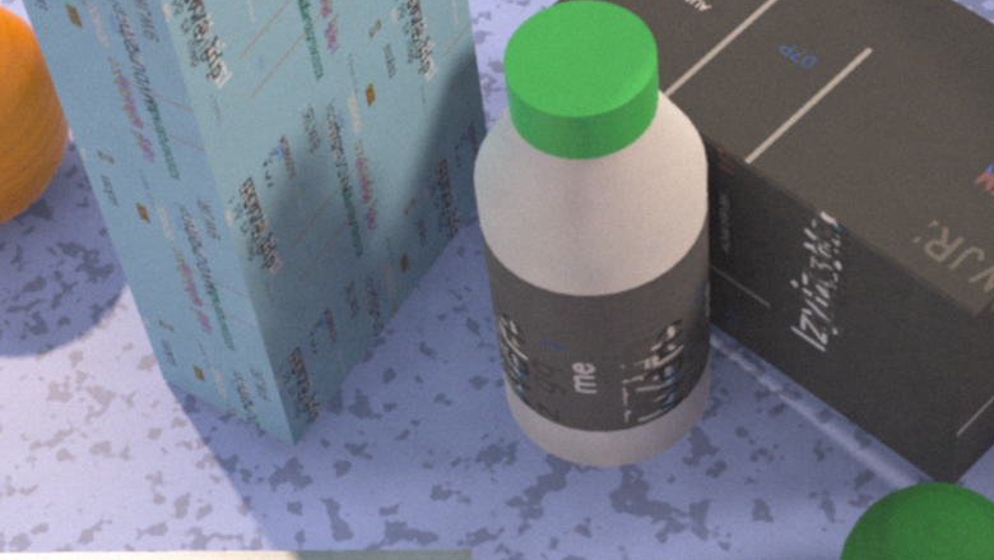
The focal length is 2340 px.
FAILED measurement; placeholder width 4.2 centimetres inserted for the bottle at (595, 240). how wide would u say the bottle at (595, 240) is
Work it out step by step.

Distance from the camera: about 48.6 cm
Edge pixels: (482, 237), (708, 229)
Apparent size = sqrt((708 - 482)^2 + (237 - 229)^2) = 226 px
Real size = distance from the camera * apparent size / focal length = 48.6 * 226 / 2340 = 4.7 cm
